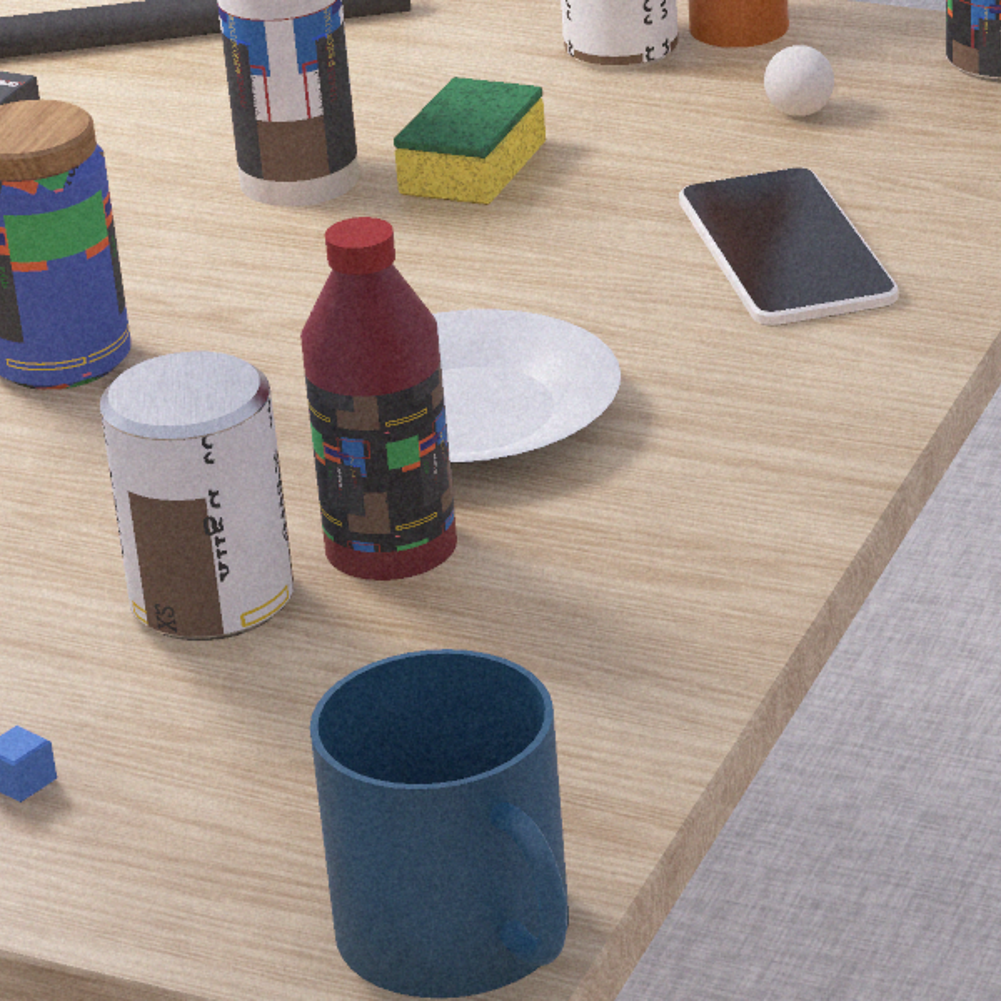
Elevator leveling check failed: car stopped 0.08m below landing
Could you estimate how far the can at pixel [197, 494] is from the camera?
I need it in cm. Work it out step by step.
Real span ≈ 7.2 cm
Edge pixels: (116, 507), (281, 484)
Span in the image = √((281 - 116)² + (507 - 484)²) = 167 px
Focal length ≈ 3420 px
Depth = focal length × real span / span in the image = 3420 × 7.2 / 167 = 147.4 cm
